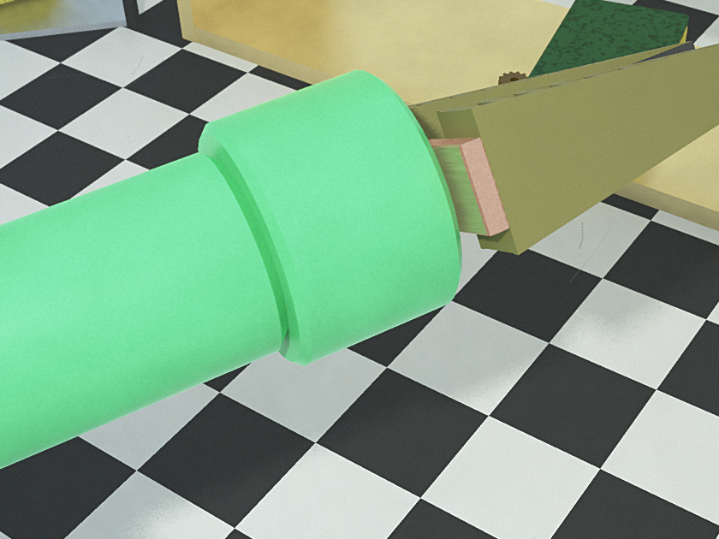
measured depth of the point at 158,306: 280 millimetres.
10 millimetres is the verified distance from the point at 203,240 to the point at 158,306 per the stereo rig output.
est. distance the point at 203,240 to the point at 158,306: 10 millimetres.
